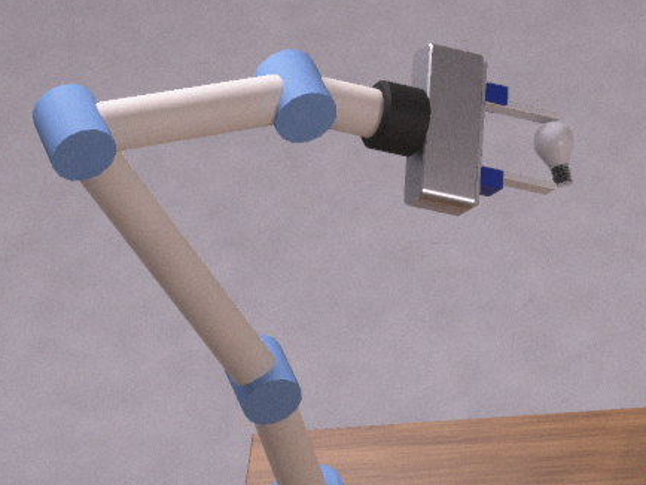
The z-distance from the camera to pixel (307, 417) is 15.4 feet.
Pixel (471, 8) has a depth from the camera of 16.7 feet.
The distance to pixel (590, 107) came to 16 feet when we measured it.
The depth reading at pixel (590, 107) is 16 feet.
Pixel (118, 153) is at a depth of 10 feet.
